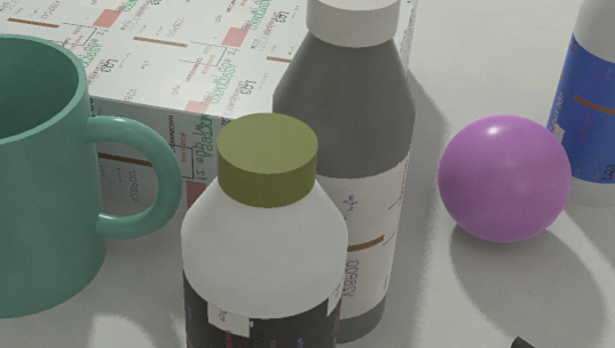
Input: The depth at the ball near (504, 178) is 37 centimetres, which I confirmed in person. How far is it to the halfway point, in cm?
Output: 18.5 cm
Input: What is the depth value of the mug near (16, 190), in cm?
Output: approximately 31.6 cm
